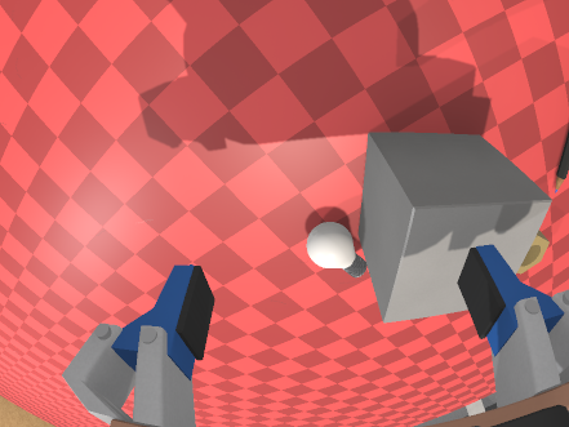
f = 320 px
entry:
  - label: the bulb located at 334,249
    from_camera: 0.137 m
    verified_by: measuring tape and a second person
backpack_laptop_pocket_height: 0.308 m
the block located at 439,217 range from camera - 0.083 m
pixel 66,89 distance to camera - 0.11 m
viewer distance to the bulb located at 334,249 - 0.137 m
